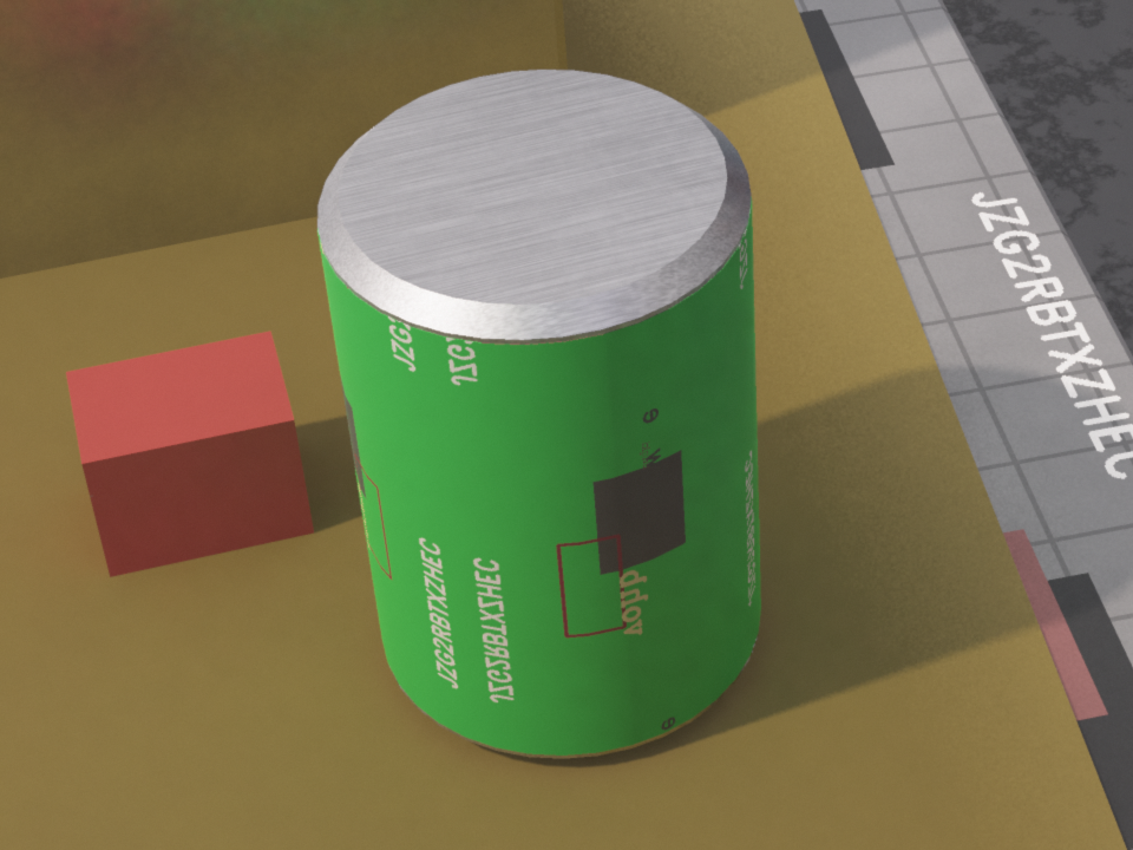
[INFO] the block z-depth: 21 inches
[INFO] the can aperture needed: 3 inches
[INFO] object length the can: 5 inches
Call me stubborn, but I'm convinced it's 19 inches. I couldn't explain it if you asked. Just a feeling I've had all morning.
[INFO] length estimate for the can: 5 inches
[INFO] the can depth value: 18 inches
